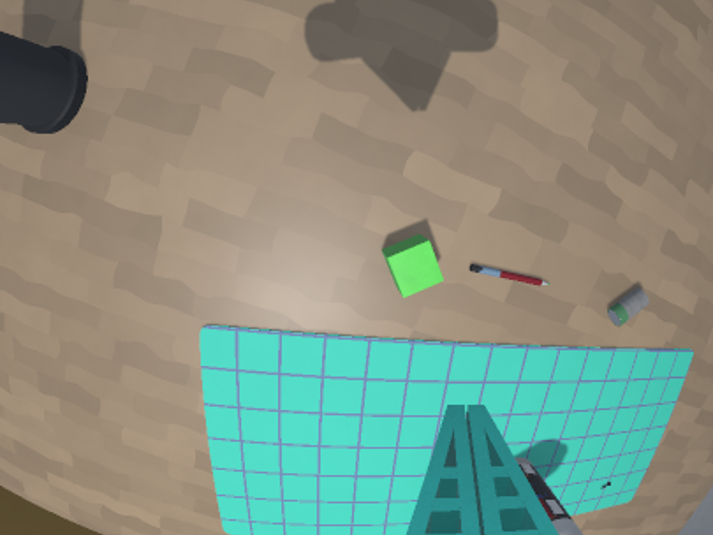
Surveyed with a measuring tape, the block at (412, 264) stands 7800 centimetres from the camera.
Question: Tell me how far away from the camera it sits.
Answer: I think there's been a mix-up: it looks like 36 centimetres, not 7800 centimetres.

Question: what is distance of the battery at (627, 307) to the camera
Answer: Close to 40.8 centimetres.

